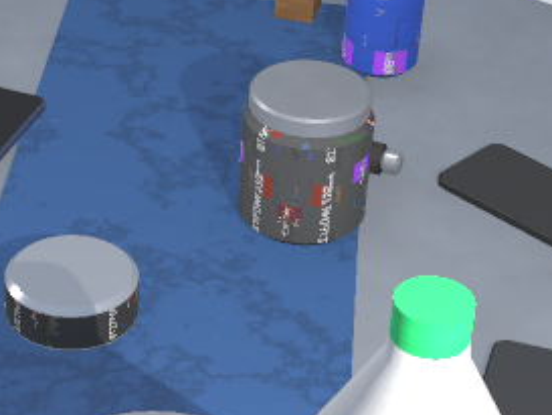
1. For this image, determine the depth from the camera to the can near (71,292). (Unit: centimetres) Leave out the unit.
109
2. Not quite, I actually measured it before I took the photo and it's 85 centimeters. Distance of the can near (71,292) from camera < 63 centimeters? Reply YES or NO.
NO.
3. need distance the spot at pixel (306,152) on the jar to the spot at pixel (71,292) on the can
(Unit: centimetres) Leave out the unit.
14
